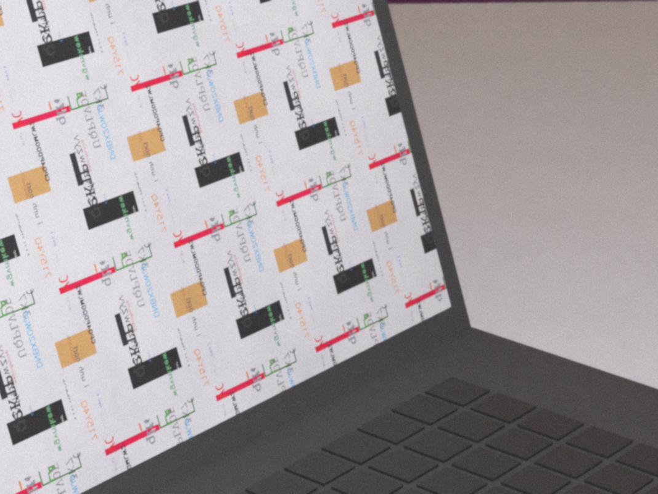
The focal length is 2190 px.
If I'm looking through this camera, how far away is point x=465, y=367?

772 mm

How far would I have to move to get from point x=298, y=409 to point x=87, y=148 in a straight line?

121 mm

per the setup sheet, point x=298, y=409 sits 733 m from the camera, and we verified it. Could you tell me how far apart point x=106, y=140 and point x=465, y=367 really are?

167 mm

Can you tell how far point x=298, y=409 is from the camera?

It looks closer to 733 mm, so I'd double-check that 733 m.

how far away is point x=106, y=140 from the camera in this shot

680 mm

